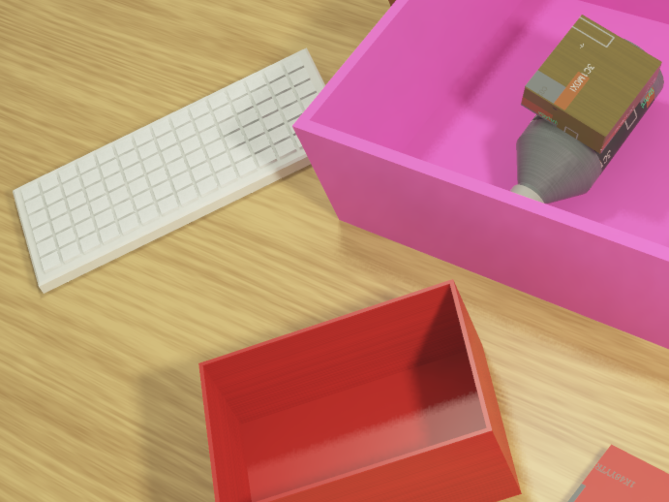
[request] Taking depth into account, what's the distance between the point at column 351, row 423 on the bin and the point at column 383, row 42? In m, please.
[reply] 0.32
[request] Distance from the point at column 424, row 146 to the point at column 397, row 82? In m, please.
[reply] 0.07
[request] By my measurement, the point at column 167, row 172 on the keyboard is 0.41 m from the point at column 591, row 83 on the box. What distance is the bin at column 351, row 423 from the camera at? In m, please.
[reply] 1.37
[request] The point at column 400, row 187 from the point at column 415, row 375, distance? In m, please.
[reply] 0.15
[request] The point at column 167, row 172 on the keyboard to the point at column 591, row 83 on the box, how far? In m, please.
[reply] 0.41
